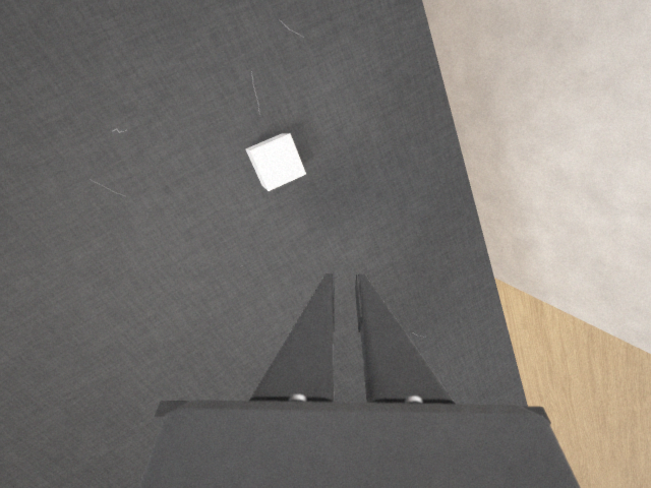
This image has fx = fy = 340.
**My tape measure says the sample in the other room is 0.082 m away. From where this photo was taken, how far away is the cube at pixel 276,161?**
Around 0.233 m.

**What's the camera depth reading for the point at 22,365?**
It's 0.246 m away.

